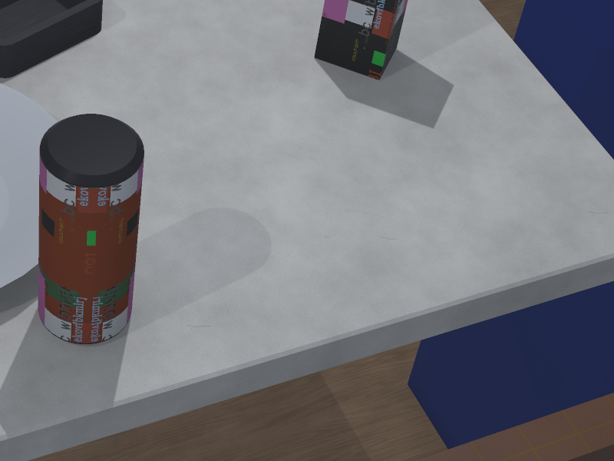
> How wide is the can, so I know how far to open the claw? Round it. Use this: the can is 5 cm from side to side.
I'll go with the given 5 cm.
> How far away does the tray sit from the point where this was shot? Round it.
Depth: 97 cm.
